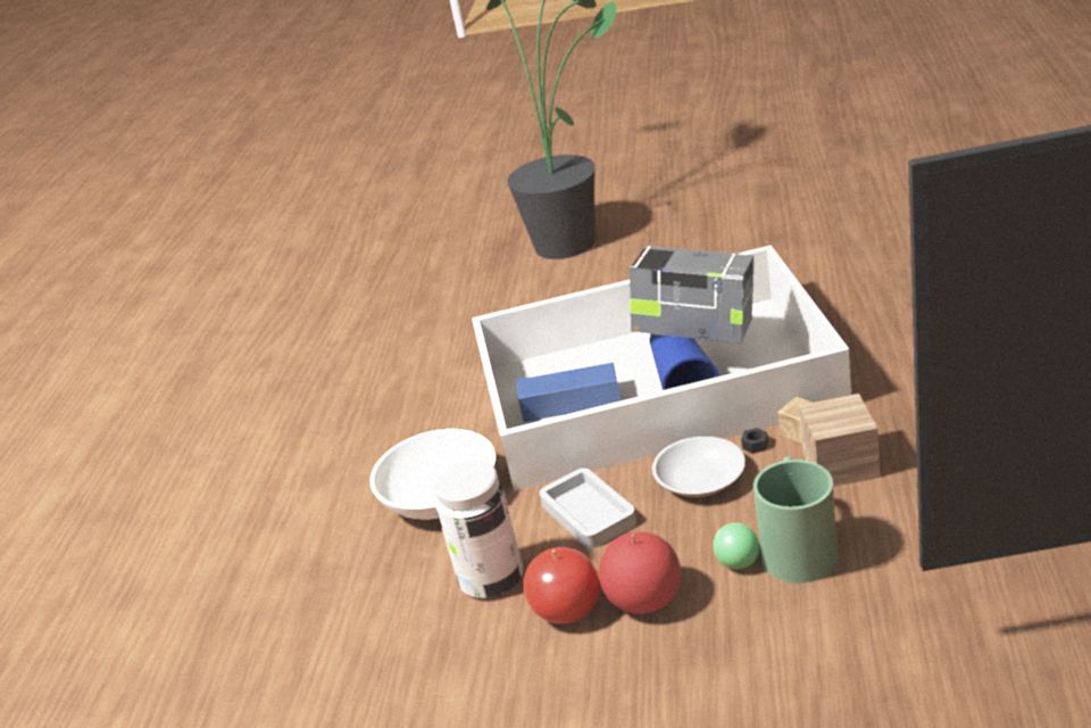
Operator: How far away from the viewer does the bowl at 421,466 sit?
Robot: 1.38 m
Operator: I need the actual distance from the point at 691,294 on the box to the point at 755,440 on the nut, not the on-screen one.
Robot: 0.19 m
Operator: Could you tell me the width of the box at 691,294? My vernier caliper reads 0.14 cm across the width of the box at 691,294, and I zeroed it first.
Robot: I think there's been a mix-up: it looks like 0.14 m, not 0.14 cm.
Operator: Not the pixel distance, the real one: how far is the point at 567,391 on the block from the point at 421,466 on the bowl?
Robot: 0.19 m
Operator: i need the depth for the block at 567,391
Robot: 1.42 m
